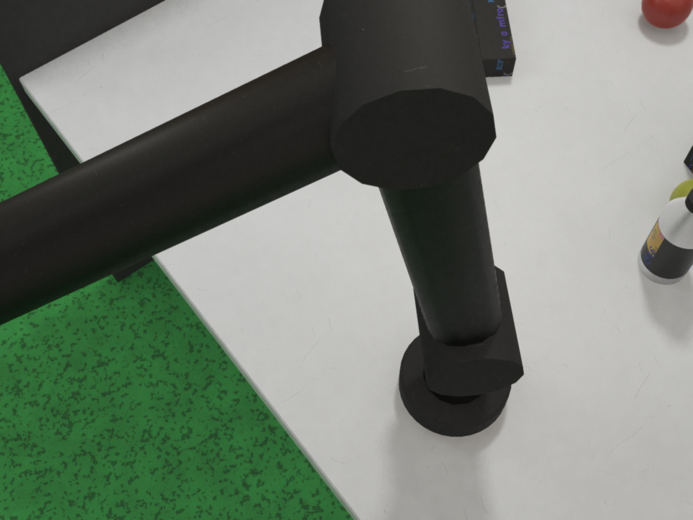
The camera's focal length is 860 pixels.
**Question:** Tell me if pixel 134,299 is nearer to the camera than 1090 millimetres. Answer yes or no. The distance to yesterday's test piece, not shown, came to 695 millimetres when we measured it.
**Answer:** no

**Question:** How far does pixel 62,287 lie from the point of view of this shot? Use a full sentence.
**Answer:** Seen from the camera, pixel 62,287 lies at a depth of 540 millimetres.

